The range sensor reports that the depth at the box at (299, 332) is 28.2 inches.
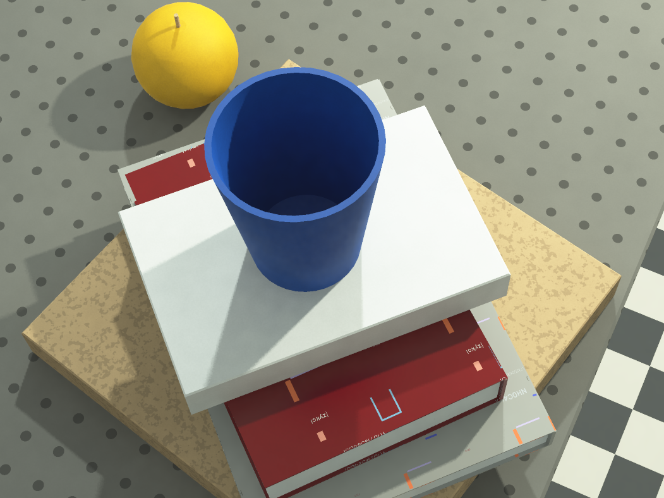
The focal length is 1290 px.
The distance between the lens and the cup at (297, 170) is 28.8 inches.
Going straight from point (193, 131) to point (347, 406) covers 11.1 inches.
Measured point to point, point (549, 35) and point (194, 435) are 15.8 inches apart.
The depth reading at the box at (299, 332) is 28.2 inches.
